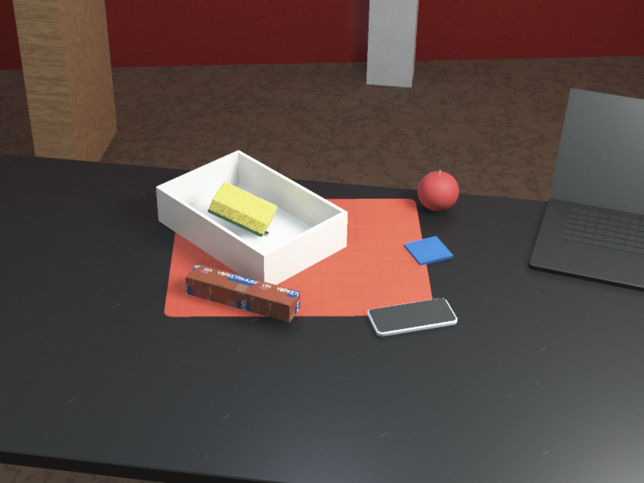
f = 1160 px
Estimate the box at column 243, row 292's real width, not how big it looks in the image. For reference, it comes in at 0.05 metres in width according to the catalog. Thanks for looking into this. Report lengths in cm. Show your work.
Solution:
Real size = 5.0 cm (as stated)
So the width is 5.0 cm.
